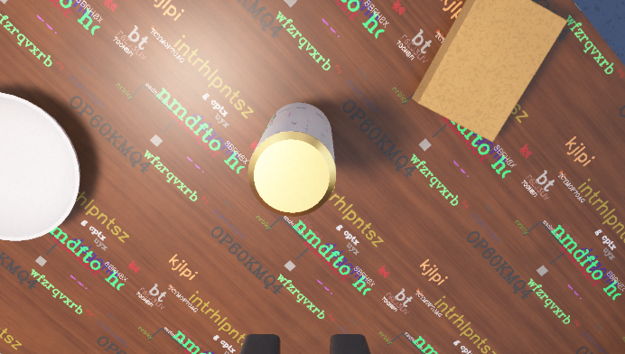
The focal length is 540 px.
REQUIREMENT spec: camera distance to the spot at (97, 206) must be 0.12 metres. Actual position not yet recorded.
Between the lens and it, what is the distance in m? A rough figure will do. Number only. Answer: 0.47
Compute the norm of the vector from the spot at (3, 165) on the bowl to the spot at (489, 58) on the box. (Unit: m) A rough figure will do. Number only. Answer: 0.4
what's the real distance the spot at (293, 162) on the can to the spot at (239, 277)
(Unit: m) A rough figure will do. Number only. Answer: 0.2
